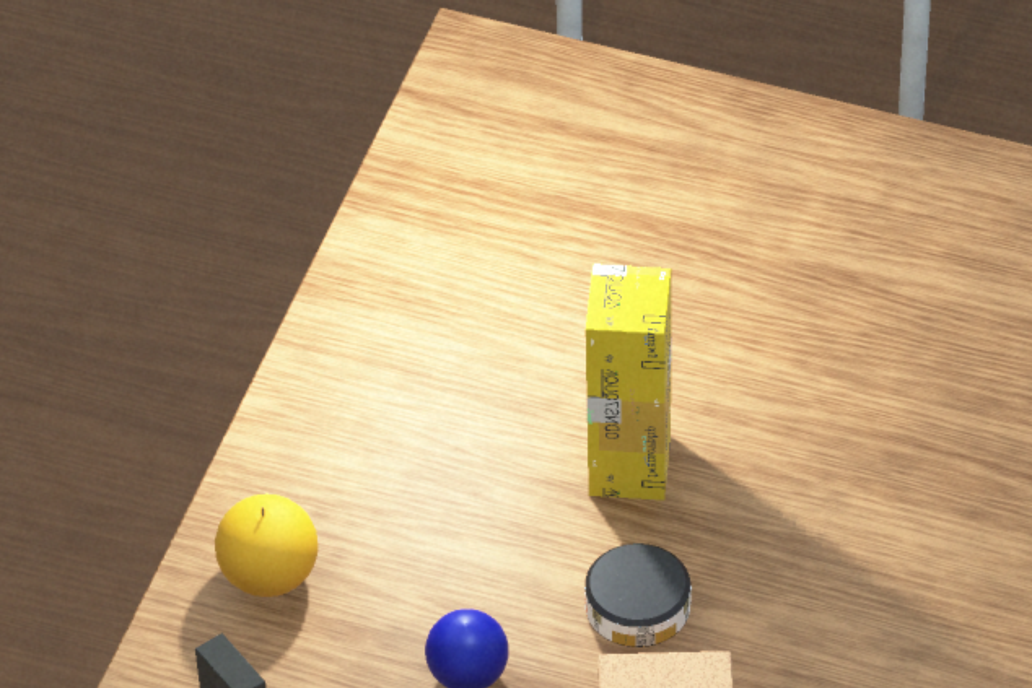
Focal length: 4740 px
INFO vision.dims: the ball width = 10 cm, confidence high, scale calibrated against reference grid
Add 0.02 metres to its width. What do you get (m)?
0.12 metres
